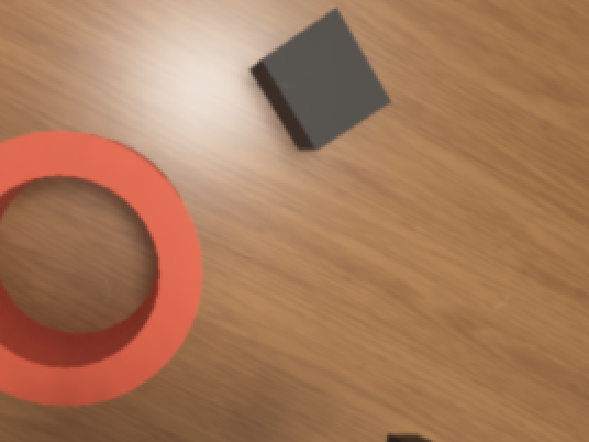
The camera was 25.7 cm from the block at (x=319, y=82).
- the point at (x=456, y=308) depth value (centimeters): 31.8
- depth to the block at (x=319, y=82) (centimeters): 25.7
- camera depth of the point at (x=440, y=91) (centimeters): 30.3
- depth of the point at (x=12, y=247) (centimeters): 26.9
